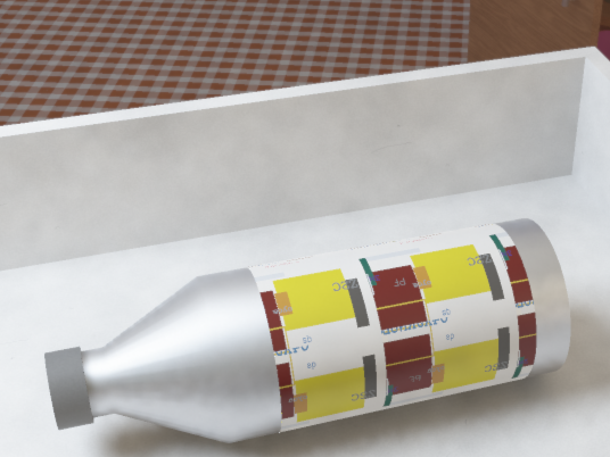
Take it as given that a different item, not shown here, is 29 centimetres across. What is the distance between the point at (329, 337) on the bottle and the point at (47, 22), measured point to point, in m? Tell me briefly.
About 1.954 metres apart.
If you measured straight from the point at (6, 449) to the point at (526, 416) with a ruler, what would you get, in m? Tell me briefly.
Looks like 0.211 metres.
